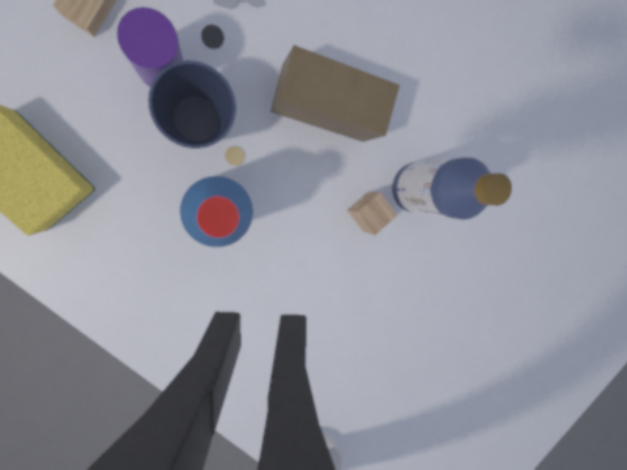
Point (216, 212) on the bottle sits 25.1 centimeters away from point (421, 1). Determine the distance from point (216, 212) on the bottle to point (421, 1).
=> 25.1 centimeters
